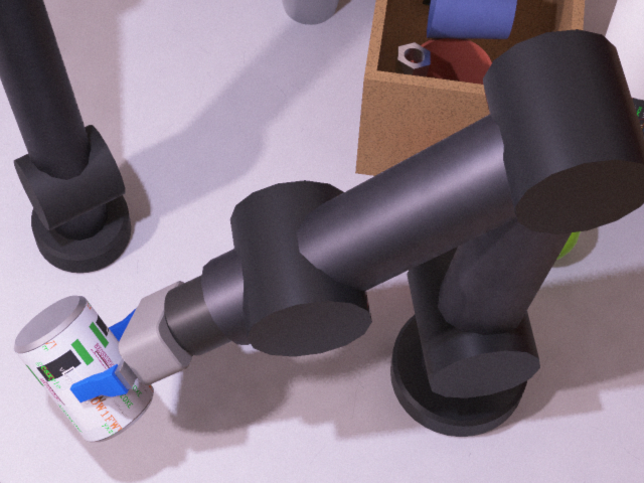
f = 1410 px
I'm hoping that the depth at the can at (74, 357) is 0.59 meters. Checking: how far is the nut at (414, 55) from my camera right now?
1.414 meters.
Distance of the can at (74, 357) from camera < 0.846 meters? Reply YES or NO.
NO.
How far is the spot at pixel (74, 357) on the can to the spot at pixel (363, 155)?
0.404 meters.
